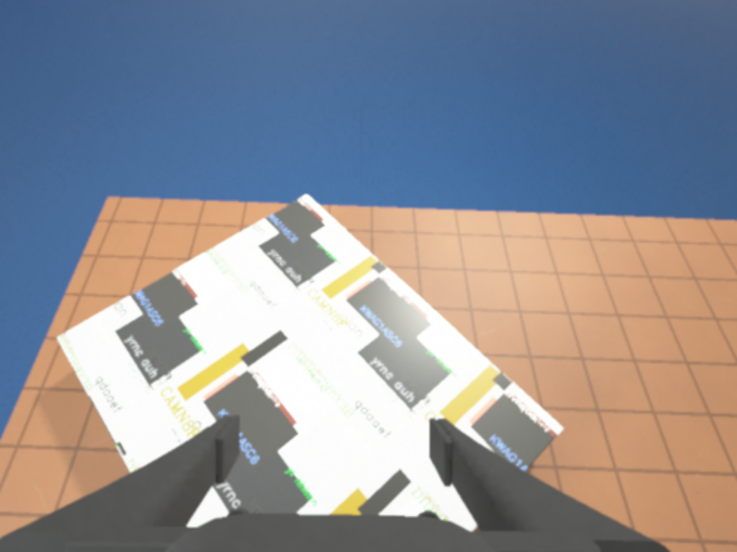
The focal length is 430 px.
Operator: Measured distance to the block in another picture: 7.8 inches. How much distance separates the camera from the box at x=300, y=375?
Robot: 9.4 inches
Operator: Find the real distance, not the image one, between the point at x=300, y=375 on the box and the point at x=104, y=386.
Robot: 4.2 inches
